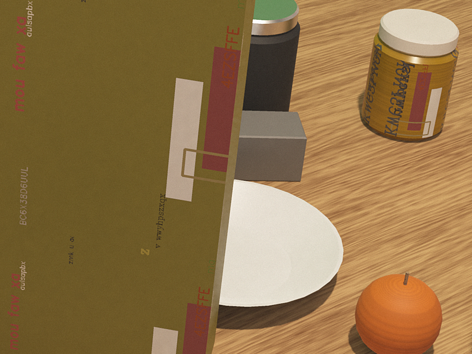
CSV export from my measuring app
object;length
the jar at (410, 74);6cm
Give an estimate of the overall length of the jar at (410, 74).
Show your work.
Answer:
Actual span = 6.0 cm (given)
So the length is 6.0 cm.
